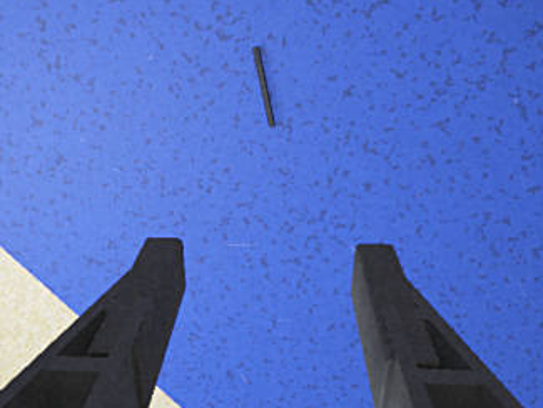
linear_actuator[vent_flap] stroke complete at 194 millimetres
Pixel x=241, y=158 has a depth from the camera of 355 millimetres.
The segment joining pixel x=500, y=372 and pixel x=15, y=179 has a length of 451 millimetres.
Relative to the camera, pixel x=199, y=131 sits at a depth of 347 millimetres.
